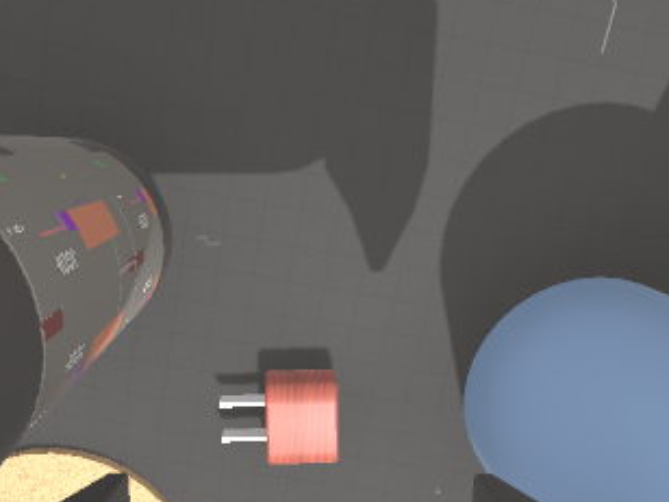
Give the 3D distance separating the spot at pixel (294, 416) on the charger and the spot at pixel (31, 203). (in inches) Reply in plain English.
Between the spot at pixel (294, 416) on the charger and the spot at pixel (31, 203), the distance is 4.5 inches.
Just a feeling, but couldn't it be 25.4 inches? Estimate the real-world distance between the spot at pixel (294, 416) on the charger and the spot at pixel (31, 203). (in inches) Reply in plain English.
In the real scene, the spot at pixel (294, 416) on the charger and the spot at pixel (31, 203) are separated by 4.5 inches, point to point.
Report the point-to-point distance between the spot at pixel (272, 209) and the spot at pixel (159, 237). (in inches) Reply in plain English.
The 3D distance between the spot at pixel (272, 209) and the spot at pixel (159, 237) comes to 1.5 inches.
